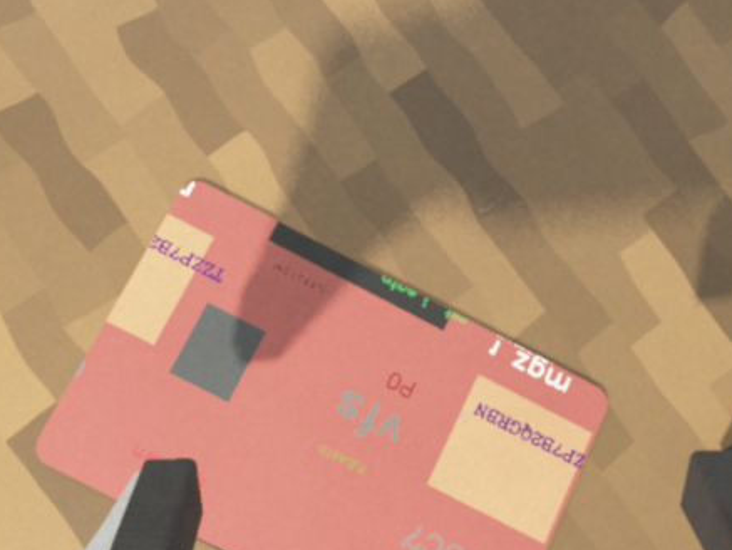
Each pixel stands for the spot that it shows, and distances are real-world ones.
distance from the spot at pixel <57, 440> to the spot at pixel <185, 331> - 27 mm
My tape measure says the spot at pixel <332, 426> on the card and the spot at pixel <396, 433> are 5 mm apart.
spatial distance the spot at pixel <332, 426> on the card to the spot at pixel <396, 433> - 5 mm
